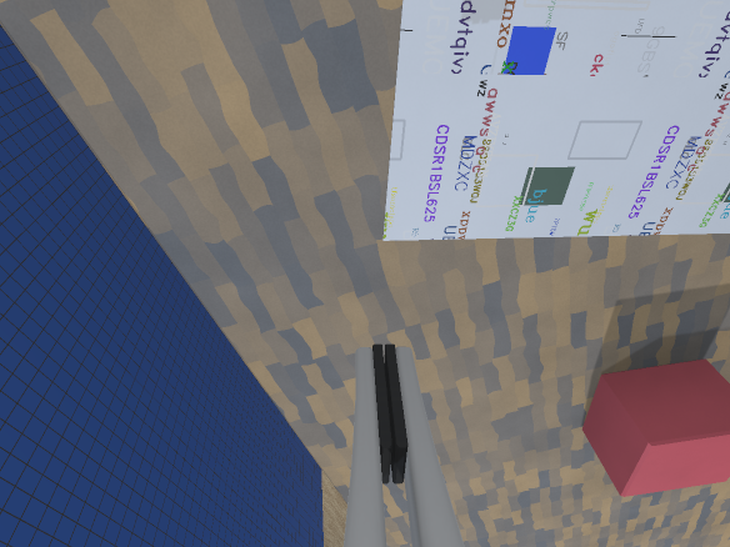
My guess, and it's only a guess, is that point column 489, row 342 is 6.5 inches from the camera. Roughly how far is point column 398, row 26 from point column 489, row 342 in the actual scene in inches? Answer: 6.2
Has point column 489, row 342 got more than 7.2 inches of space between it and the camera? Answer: yes
